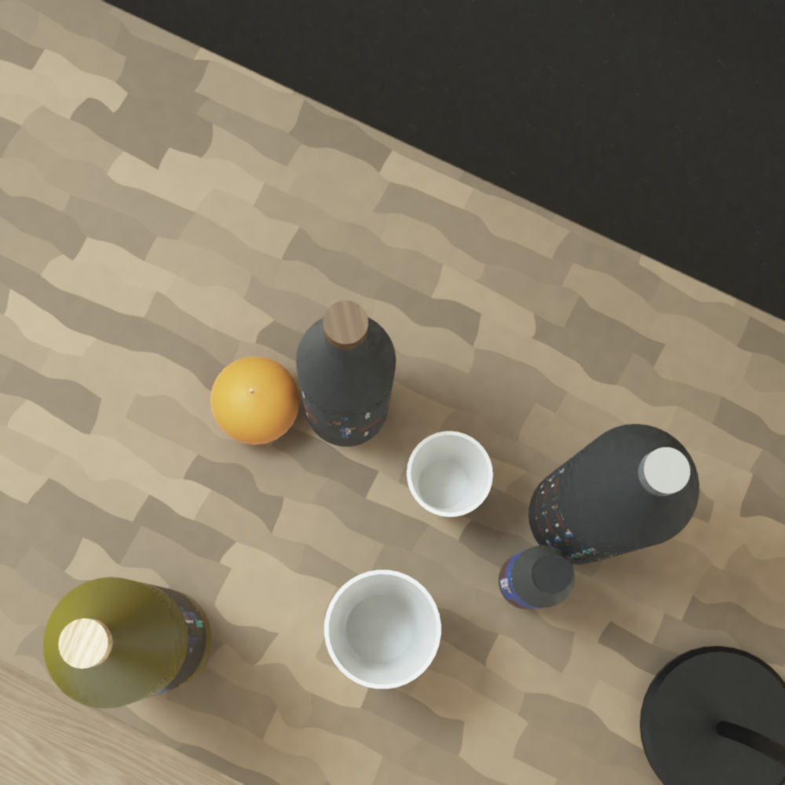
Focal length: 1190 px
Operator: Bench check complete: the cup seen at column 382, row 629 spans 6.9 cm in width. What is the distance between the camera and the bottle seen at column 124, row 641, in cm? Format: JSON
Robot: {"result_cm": 58.4}
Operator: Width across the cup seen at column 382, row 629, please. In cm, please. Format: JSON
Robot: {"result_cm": 6.9}
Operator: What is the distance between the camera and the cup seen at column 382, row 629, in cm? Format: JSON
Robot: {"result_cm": 79.4}
